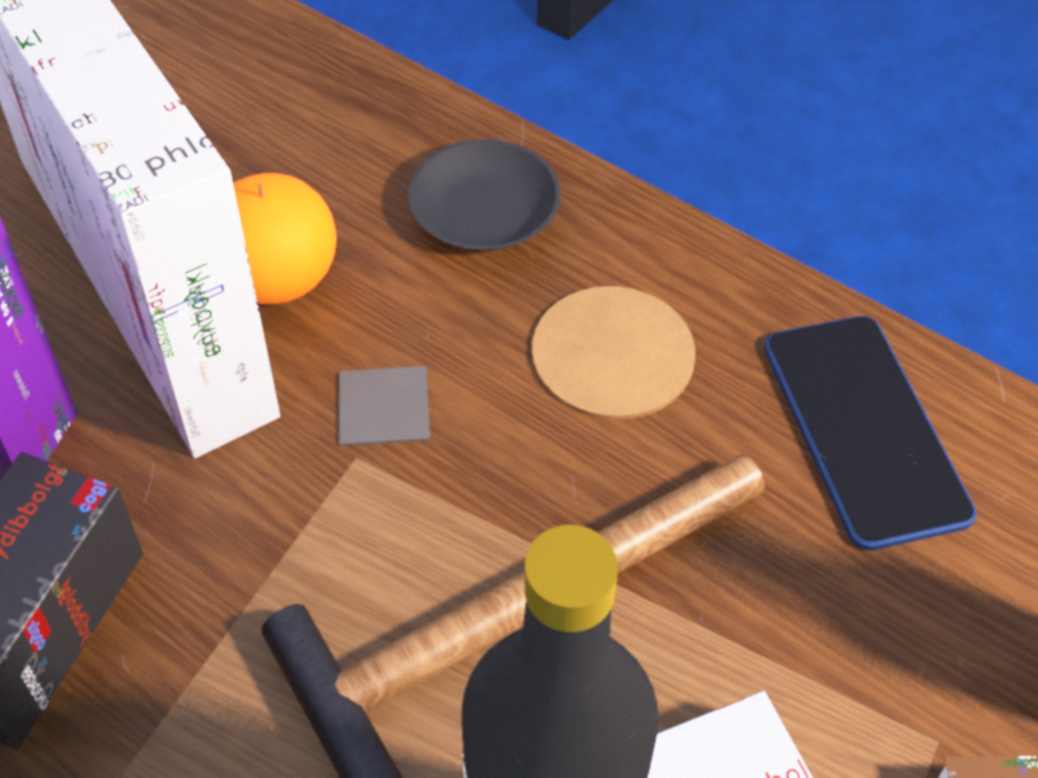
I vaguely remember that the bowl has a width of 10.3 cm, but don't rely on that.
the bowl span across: 10.1 cm
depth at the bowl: 98 cm
